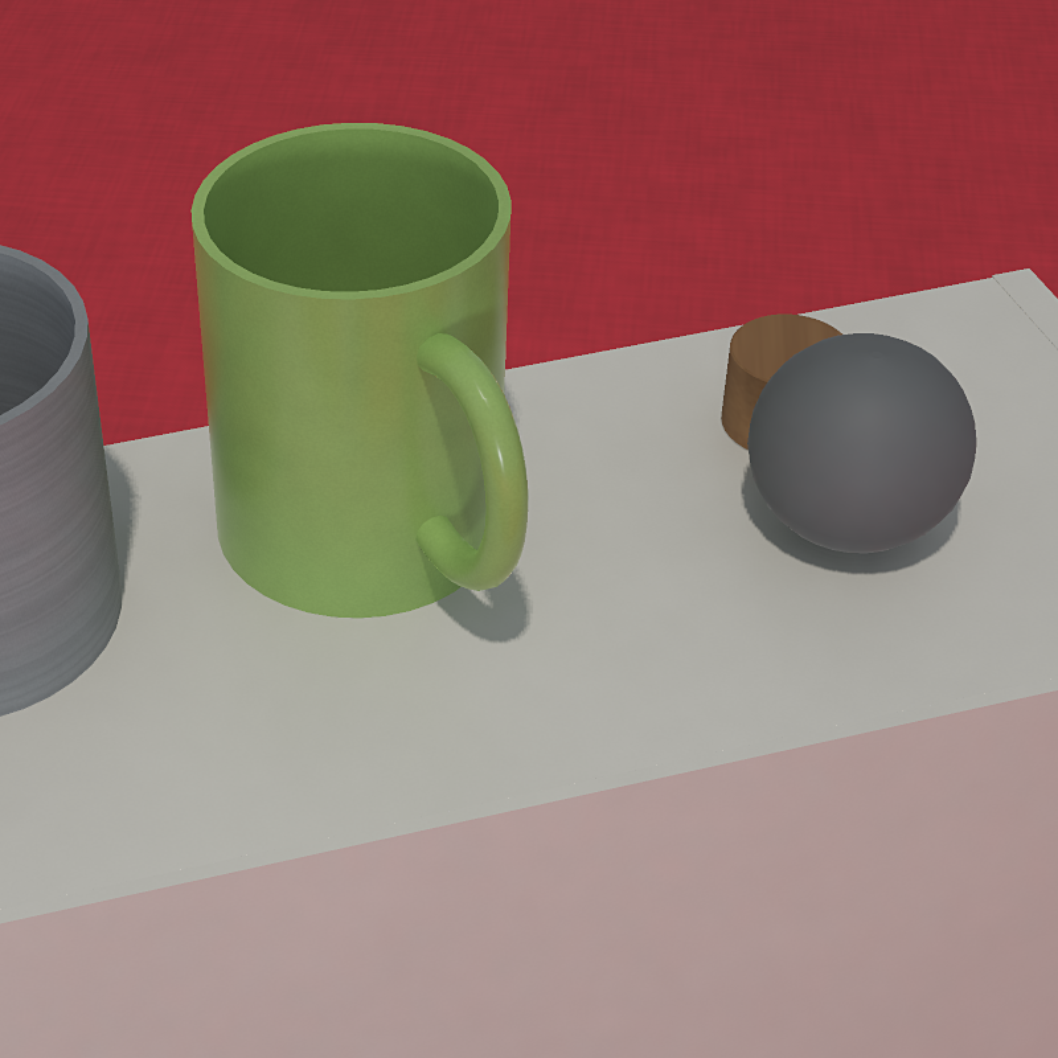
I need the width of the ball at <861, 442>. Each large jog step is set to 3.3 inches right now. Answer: Maybe 2.2 inches.
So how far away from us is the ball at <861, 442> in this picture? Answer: Roughly 20.4 inches from the viewpoint.
